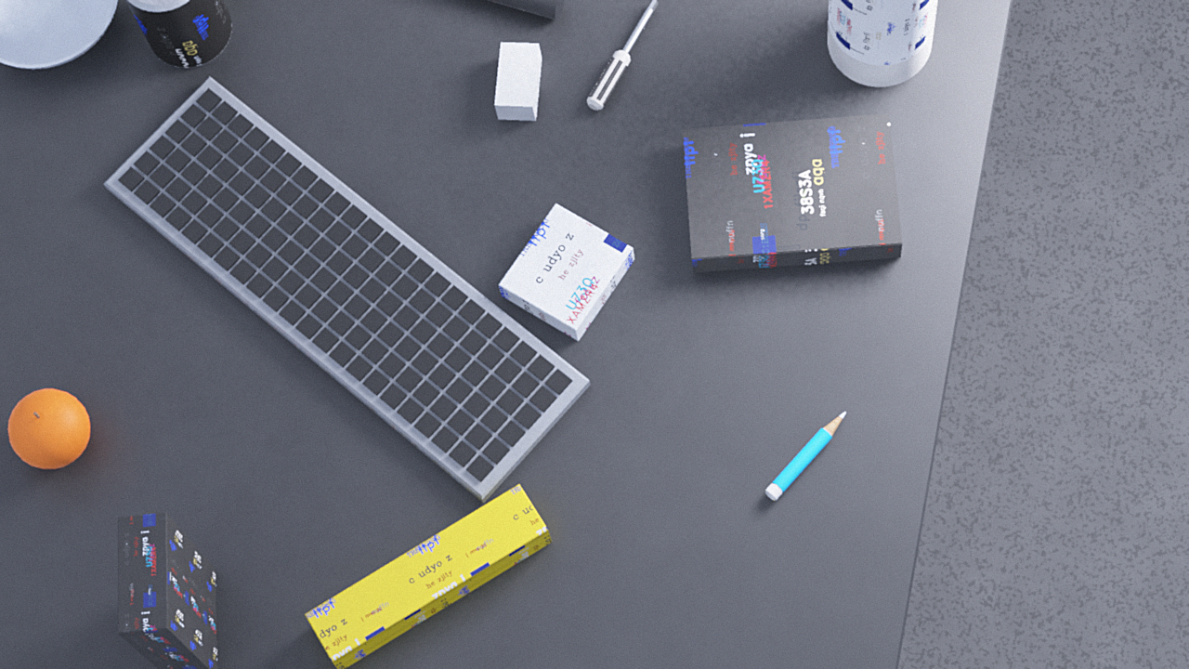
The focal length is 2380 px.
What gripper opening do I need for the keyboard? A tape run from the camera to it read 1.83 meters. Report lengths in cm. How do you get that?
Distance = 183.0 cm (from the question)
Edges: (295, 346), (395, 226)
Apparent size = sqrt((395 - 295)**2 + (346 - 226)**2) = 156 px
Real size = distance * apparent size / focal length = 183.0 * 156 / 2380 = 12.0 cm
